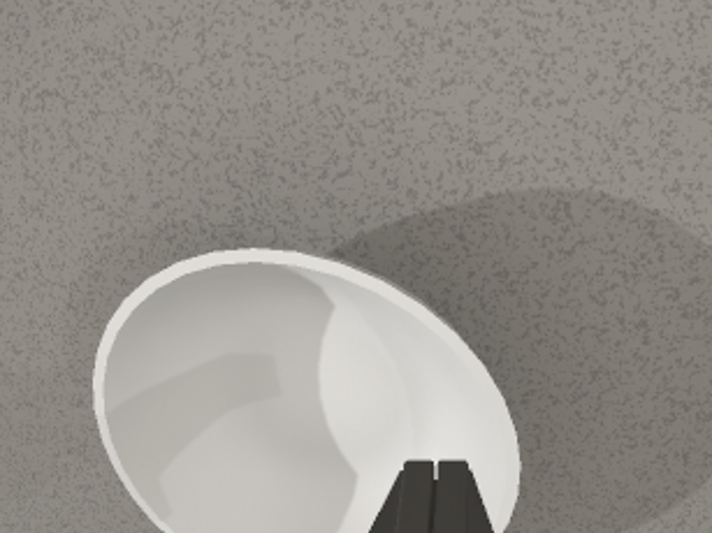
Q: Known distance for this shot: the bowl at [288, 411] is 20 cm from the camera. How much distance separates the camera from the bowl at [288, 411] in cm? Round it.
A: 20 cm
